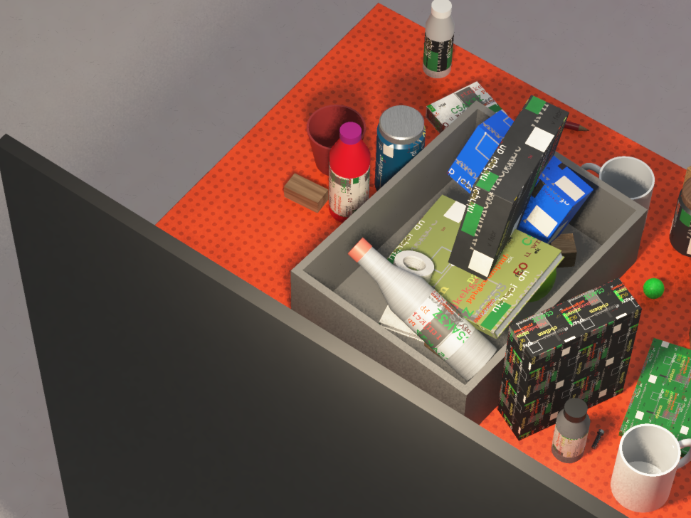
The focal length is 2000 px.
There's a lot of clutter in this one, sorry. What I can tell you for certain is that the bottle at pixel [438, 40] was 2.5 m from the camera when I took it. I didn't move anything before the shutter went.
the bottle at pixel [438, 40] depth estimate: 2.5 m
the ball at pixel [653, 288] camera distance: 2.34 m
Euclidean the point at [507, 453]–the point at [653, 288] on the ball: 0.58 m
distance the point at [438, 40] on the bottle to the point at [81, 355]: 0.61 m
